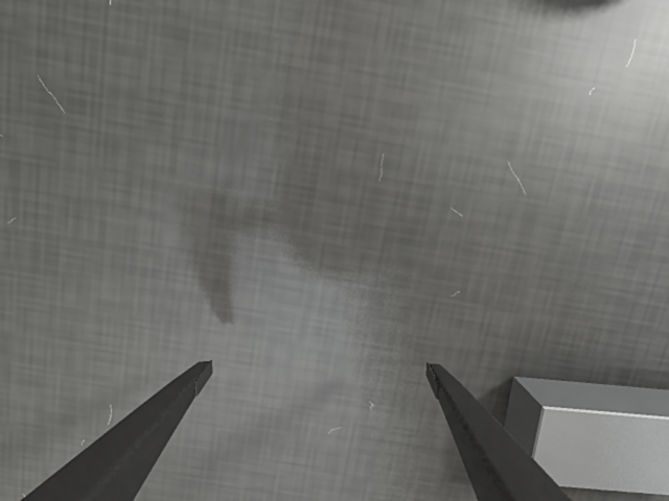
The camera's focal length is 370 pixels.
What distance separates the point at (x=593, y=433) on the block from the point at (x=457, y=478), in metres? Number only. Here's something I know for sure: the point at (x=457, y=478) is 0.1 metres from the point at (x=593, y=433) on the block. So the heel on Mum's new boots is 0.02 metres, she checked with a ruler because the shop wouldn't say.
0.1
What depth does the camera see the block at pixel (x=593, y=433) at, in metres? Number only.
0.23
